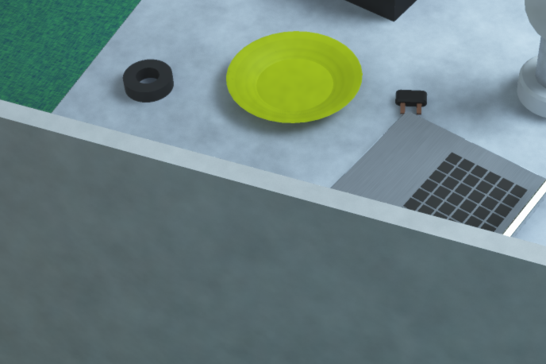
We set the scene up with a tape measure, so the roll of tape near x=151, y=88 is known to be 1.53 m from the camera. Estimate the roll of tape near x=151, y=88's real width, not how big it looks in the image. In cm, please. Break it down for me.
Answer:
Distance ≈ 153.0 cm (as stated)
Edges: (123, 84), (172, 76)
Size in the image = √((172 − 123)² + (84 − 76)²) = 50 px
Focal length ≈ 1130 px
Real size = distance × size in the image / focal length = 153.0 × 50 / 1130 = 6.8 cm
